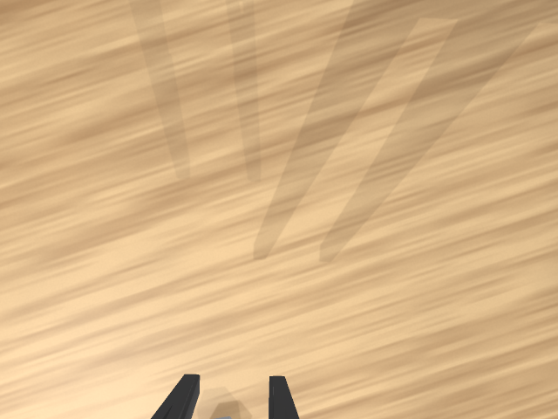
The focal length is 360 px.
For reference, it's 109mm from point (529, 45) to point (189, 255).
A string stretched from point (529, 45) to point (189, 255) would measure 109mm.
